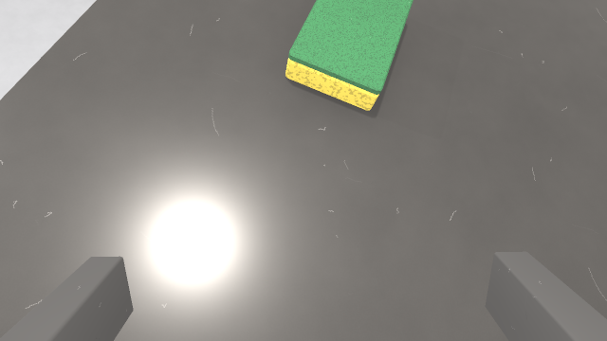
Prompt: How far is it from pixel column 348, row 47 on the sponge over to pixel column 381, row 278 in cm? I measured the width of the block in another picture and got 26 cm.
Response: 15.4

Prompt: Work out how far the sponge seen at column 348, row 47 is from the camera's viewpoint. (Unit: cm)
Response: 25.5

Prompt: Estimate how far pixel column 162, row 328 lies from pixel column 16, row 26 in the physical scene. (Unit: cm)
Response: 151.9

